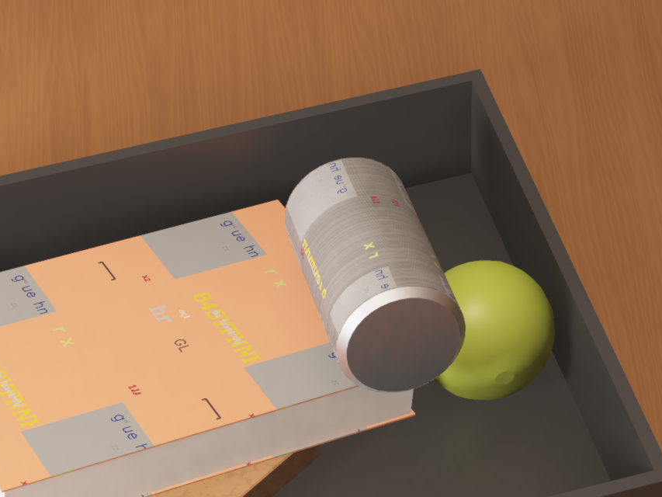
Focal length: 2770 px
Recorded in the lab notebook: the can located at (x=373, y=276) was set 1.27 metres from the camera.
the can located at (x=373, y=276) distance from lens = 1.27 metres
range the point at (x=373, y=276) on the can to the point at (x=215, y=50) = 0.31 metres
